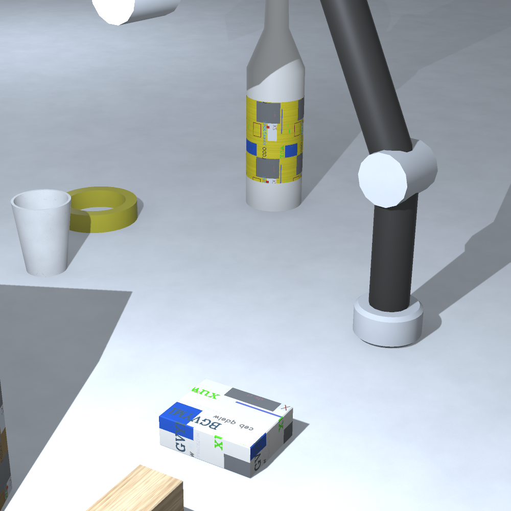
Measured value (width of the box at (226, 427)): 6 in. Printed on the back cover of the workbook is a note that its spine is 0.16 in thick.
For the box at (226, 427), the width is 6 in.
